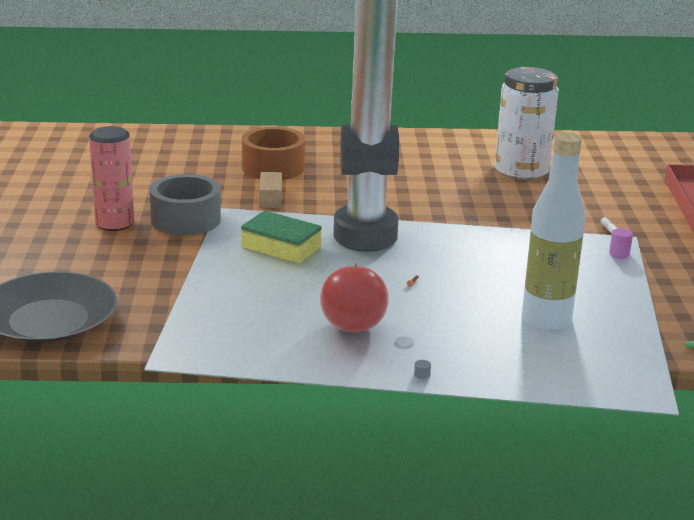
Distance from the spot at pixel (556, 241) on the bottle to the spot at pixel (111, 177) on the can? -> Around 59cm
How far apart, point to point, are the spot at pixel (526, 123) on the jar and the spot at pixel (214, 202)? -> Around 48cm
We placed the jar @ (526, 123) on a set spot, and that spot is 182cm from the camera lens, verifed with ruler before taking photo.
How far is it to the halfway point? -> 91cm
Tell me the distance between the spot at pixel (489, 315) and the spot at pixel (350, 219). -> Around 25cm
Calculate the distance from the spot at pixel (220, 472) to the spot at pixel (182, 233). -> Around 74cm
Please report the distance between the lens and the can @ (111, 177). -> Around 163cm
